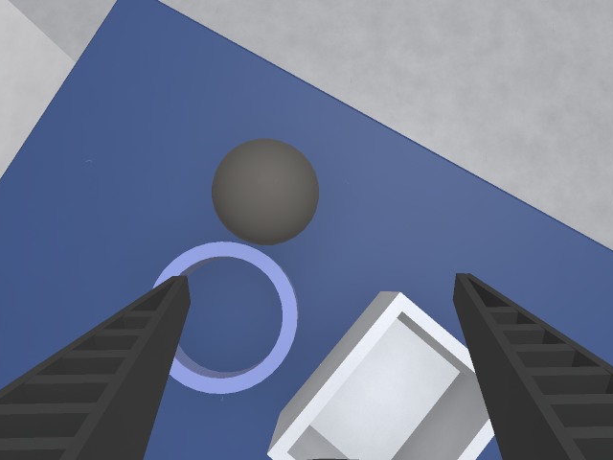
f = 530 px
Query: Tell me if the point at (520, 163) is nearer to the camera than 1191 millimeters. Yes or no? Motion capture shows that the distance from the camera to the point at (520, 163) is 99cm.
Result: yes
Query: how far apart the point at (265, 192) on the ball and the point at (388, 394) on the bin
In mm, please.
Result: 121 millimeters
